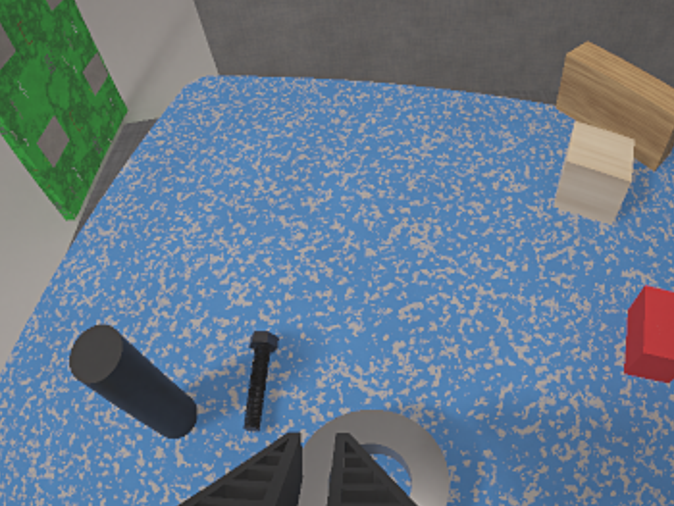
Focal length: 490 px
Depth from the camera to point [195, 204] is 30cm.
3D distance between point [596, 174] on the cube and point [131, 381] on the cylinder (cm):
24
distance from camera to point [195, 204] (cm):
30
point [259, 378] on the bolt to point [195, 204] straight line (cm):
13
